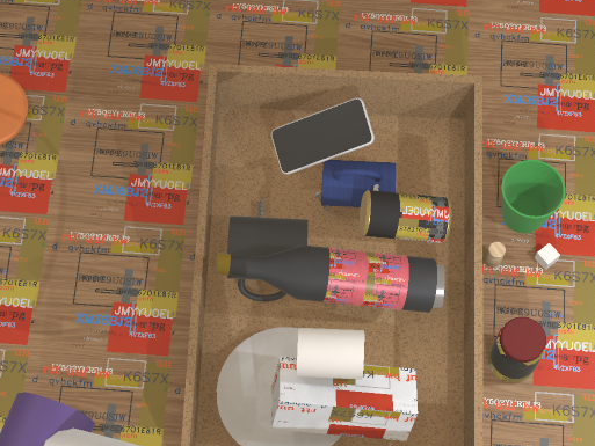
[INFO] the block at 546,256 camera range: 2.19 metres
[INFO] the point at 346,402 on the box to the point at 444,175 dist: 0.43 metres
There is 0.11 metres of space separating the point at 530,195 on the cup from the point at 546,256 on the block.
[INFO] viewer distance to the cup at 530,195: 2.3 metres
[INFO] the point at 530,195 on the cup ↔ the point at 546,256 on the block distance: 0.11 metres
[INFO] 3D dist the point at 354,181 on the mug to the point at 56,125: 0.48 metres
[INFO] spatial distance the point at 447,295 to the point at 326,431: 0.29 metres
